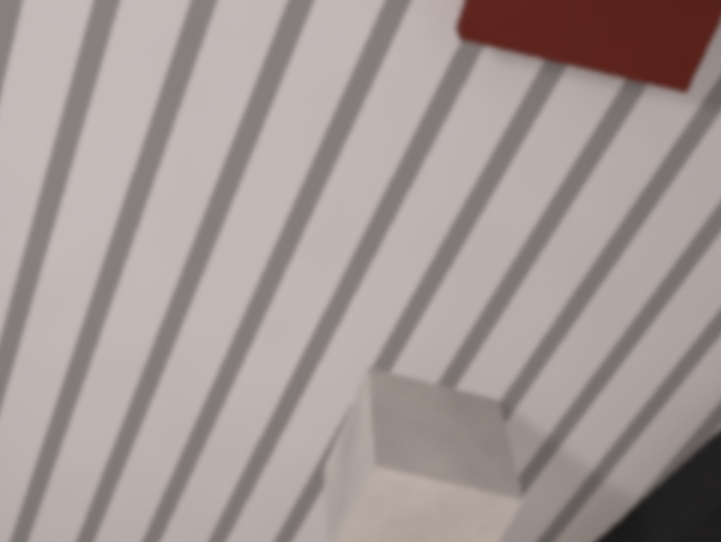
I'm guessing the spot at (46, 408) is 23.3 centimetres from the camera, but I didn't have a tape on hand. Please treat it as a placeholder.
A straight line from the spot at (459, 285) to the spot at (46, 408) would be 13.4 centimetres long.
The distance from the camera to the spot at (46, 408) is 29.2 centimetres.
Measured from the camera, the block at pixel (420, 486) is 25.6 centimetres away.
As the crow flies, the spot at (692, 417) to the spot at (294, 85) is 16.6 centimetres.
